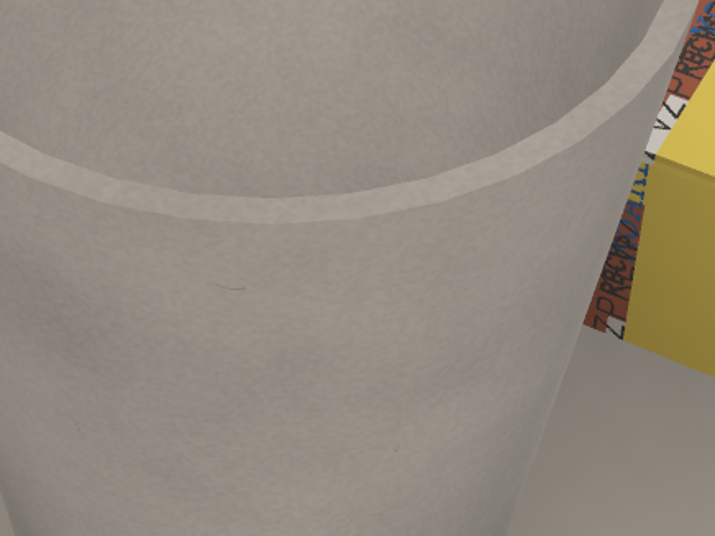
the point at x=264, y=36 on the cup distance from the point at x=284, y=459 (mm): 70
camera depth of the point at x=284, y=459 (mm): 261
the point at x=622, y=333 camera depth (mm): 346
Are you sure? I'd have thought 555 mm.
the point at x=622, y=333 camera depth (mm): 346
